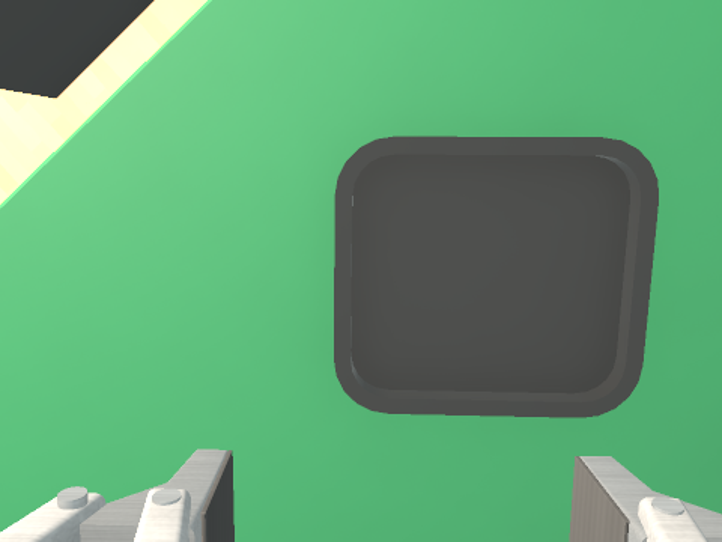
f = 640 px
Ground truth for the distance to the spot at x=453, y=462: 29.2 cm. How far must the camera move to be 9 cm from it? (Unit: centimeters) 20.2 cm
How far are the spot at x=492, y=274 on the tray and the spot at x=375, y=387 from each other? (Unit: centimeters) 7 cm
